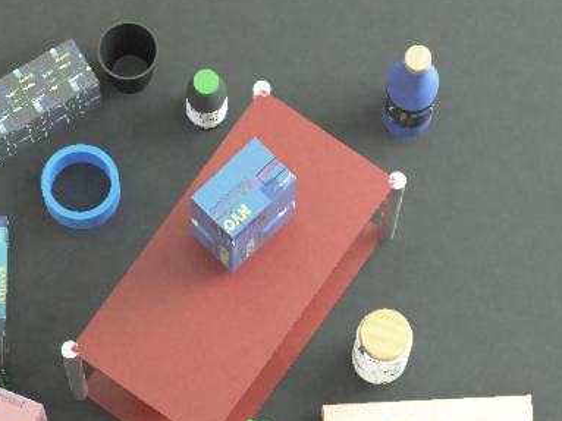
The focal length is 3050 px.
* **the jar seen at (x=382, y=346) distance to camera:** 3.52 m
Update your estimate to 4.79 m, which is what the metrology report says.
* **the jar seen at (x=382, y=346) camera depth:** 4.79 m
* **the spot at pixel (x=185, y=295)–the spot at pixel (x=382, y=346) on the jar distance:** 0.34 m
